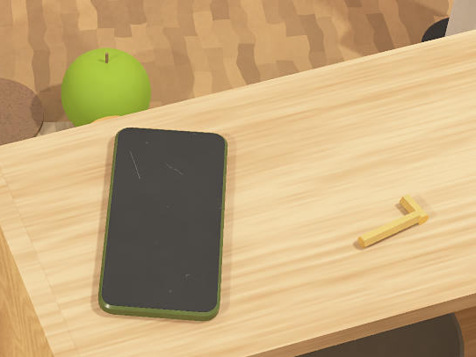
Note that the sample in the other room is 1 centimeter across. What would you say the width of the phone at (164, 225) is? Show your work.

Depth ≈ 102.1 cm
Endpoints: (106, 220), (223, 228)
Apparent size = sqrt((223 - 106)^2 + (228 - 220)^2) = 117 px
Focal length ≈ 1590 px
Real size = depth * apparent size / focal length = 102.1 * 117 / 1590 = 7.5 cm
